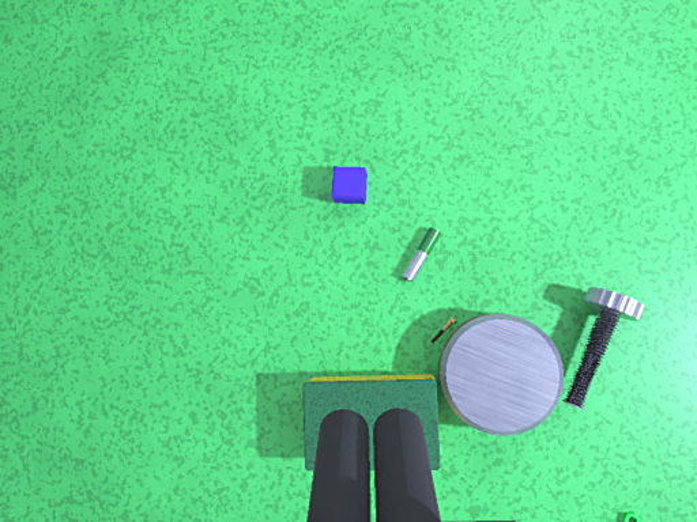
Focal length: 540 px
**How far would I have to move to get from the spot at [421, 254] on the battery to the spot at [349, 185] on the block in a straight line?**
7.7 cm

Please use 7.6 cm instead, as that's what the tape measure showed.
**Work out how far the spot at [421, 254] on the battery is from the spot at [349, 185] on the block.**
7.6 cm

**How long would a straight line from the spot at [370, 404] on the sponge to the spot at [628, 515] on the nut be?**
19.9 cm

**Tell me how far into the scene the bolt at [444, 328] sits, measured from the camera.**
41 cm

